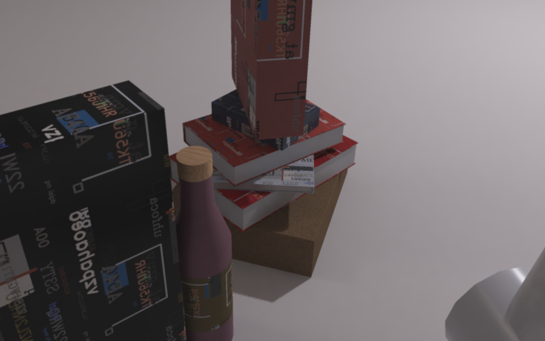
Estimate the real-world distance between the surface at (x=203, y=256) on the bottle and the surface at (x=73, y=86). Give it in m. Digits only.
0.697
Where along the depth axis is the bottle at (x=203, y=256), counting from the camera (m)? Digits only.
0.497
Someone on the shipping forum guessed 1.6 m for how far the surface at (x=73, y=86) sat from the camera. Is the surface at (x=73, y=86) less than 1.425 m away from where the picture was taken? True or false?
True
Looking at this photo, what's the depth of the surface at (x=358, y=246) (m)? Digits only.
0.718
